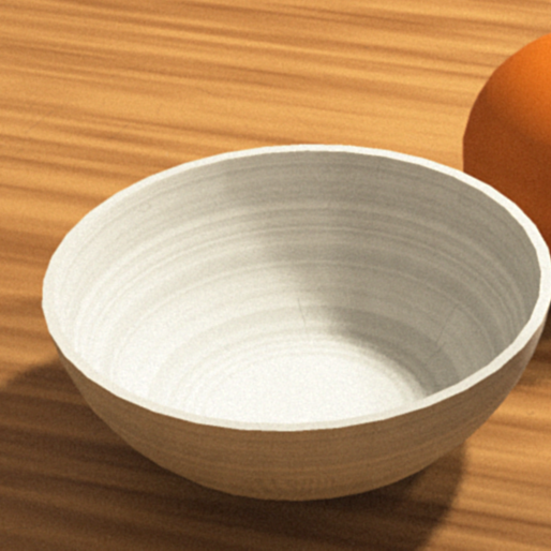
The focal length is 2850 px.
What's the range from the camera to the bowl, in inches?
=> 30.4 inches
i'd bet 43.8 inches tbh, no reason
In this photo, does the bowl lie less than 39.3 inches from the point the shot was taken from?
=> yes
